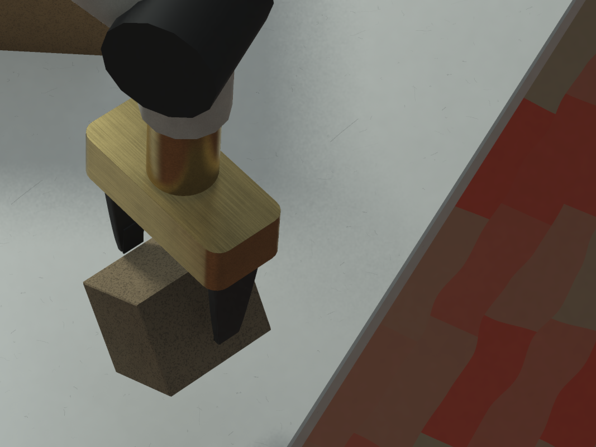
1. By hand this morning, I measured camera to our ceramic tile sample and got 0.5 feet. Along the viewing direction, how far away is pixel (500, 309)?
10.9 feet
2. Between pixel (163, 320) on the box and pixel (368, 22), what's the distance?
1.5 feet
